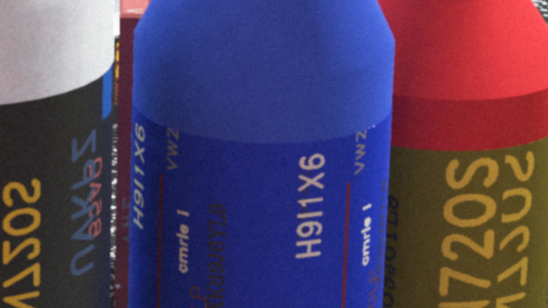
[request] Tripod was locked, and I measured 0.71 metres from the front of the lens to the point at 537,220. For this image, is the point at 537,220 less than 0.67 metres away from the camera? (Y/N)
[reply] N
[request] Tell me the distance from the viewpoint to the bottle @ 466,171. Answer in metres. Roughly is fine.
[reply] 0.69 metres
